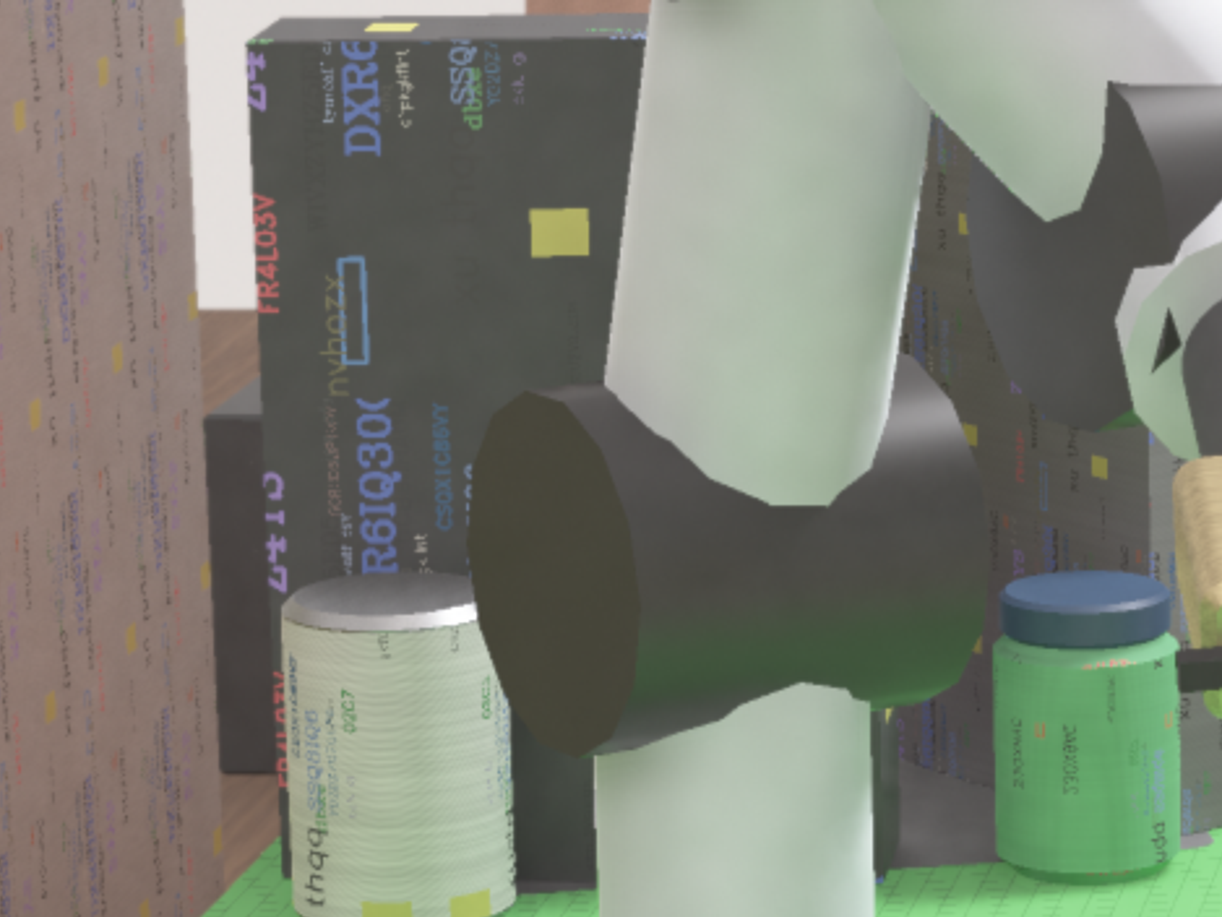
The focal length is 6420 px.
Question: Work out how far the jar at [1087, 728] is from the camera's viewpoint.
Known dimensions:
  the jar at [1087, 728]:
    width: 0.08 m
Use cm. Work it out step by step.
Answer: Actual span: about 8.0 cm (as stated)
Opposite edges: (996, 728), (1179, 728)
Span in pixels = 1179 - 996 = 183 px
Depth = focal length * actual span / span in pixels = 6420 * 8.0 / 183 = 280.7 cm
